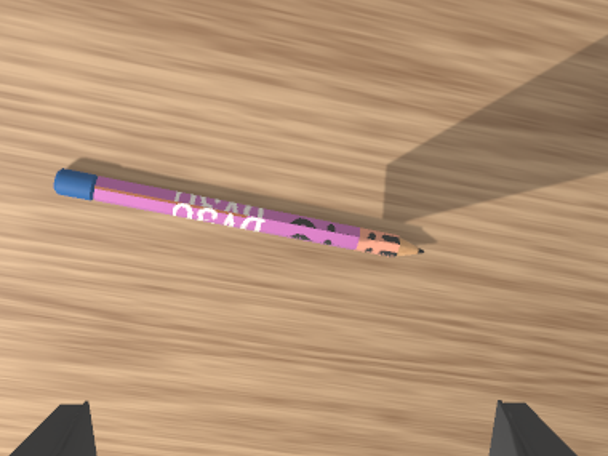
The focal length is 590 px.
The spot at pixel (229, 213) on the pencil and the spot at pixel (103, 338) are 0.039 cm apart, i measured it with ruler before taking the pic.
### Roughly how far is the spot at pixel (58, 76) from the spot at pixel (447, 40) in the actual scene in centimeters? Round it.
11 cm

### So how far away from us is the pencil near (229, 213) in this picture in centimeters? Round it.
17 cm

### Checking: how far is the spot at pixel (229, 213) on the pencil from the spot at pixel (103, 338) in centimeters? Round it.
I think there's been a mix-up: it looks like 6 cm, not 0.039 cm.

